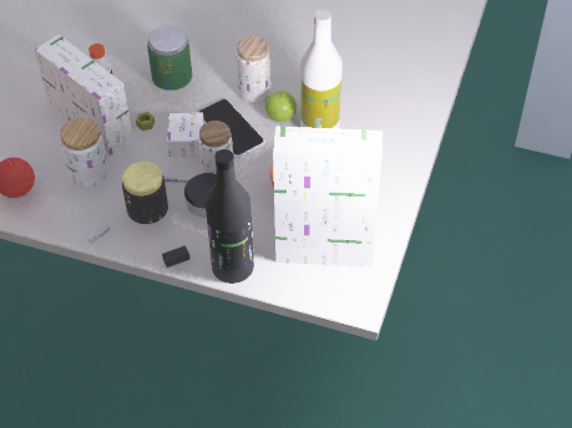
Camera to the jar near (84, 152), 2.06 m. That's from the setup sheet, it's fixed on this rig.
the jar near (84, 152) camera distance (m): 2.06
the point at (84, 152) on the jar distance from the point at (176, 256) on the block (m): 0.26
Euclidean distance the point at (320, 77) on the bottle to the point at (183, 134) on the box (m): 0.29
